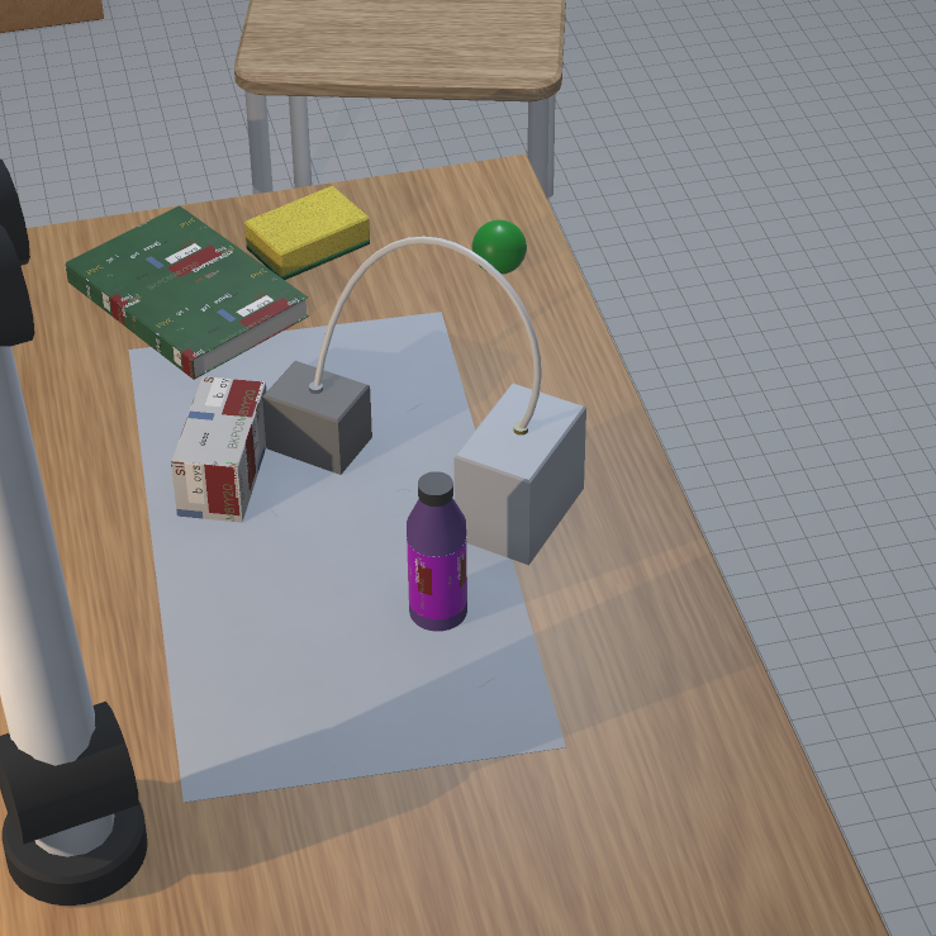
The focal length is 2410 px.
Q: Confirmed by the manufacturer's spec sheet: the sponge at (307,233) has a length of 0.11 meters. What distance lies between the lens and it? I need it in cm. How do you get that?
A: Physical span: about 11.0 cm (from the question)
Edges: (254, 255), (362, 210)
Span in pixels = sqrt((362 - 254)^2 + (255 - 210)^2) = 117 px
Depth = focal length * physical span / span in pixels = 2410 * 11.0 / 117 = 226.6 cm
